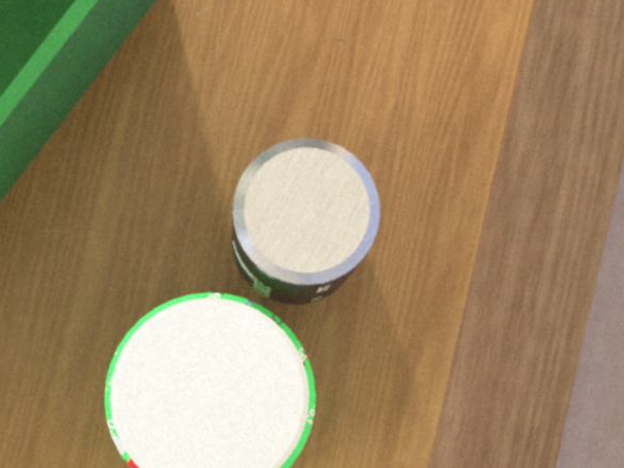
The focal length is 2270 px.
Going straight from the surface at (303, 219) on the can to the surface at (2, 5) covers 0.205 metres.
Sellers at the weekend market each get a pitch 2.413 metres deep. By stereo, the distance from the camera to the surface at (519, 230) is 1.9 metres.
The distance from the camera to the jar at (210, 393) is 0.808 metres.
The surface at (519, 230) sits 1.9 metres from the camera.
